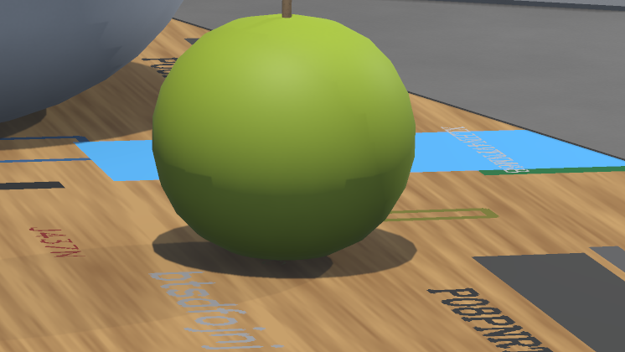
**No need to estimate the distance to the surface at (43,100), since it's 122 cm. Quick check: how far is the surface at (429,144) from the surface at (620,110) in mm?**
78 mm

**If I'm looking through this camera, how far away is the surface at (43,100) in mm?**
1220 mm, going by the figure you gave.

